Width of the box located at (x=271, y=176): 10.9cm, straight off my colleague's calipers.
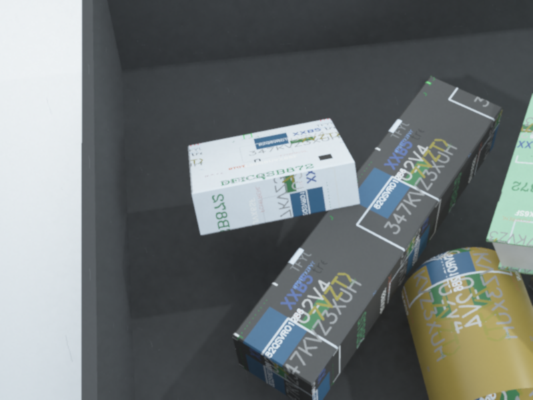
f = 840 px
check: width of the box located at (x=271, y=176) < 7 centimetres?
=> Nope
